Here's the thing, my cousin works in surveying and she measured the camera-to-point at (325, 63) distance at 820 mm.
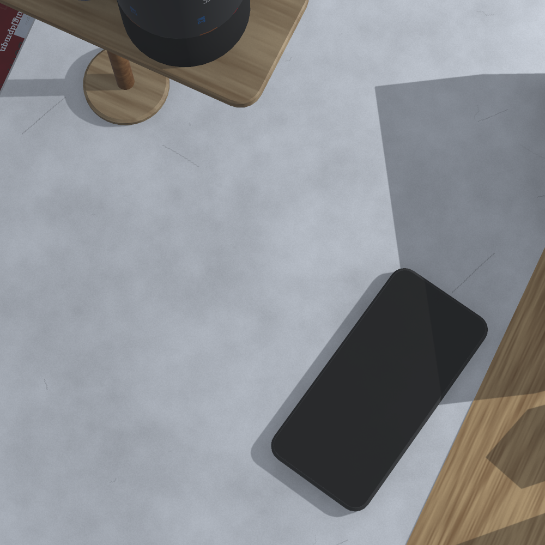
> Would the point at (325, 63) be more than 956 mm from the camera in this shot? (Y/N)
N
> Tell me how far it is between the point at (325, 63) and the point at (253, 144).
62 mm
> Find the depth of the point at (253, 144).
808 mm
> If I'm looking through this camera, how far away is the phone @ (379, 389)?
765 mm
